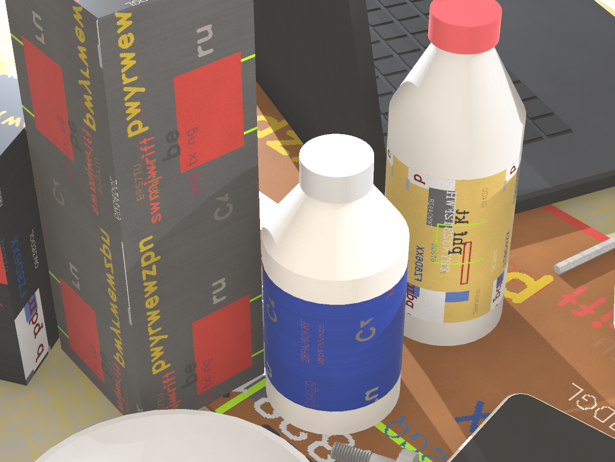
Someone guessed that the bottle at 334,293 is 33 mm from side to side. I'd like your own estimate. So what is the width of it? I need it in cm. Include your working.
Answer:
Distance from the camera ≈ 54.6 cm
Edges: (262, 284), (406, 284)
Apparent span = 406 - 262 = 144 px
Focal length ≈ 1300 px
Physical span = distance from the camera * apparent span / focal length = 54.6 * 144 / 1300 = 6.0 cm
